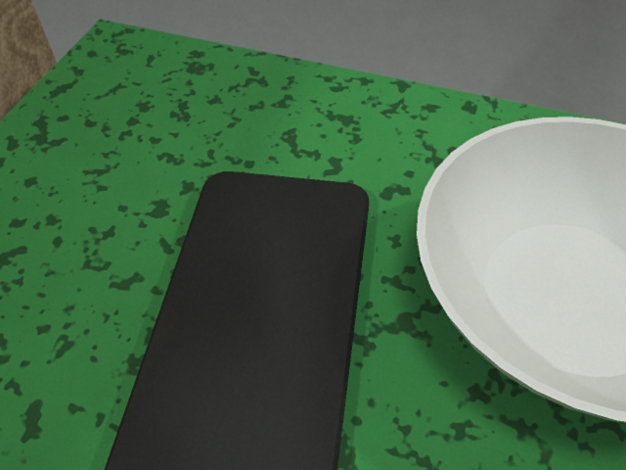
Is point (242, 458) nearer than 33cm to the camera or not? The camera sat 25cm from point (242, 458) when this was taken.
Yes

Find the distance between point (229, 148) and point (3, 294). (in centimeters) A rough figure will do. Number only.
15

